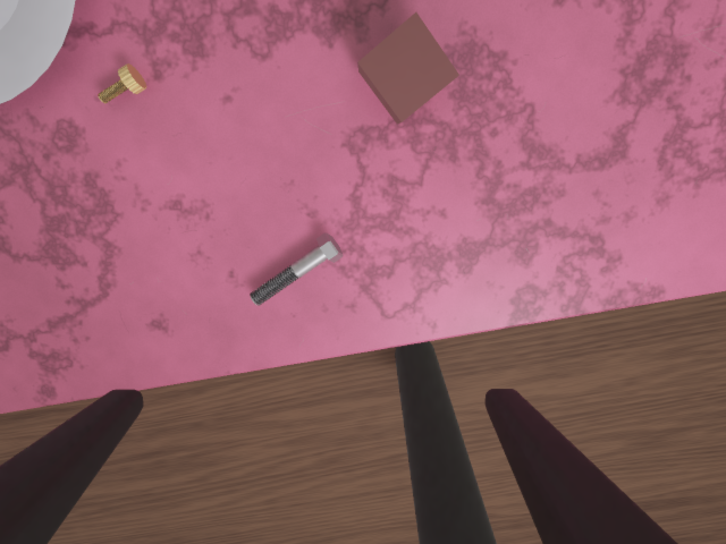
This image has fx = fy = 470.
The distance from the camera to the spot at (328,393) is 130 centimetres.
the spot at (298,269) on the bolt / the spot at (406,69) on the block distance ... 15 centimetres
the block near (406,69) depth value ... 27 centimetres
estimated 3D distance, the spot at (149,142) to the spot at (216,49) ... 8 centimetres
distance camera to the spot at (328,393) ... 130 centimetres
